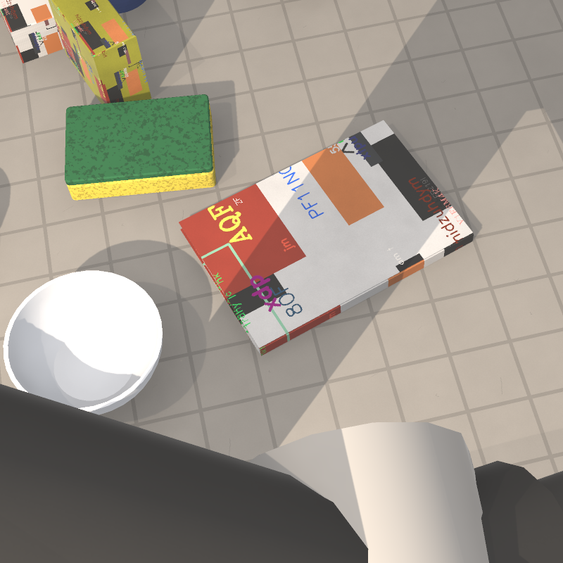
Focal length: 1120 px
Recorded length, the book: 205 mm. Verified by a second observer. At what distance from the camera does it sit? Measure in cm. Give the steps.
Physical span = 20.5 cm, as given
Endpoints: (218, 289), (427, 176)
Span in pixels = √((427 − 218)² + (289 − 176)²) = 238 px
Distance = focal length × physical span ÷ span in pixels = 1120 × 20.5 ÷ 238 = 96.5 cm
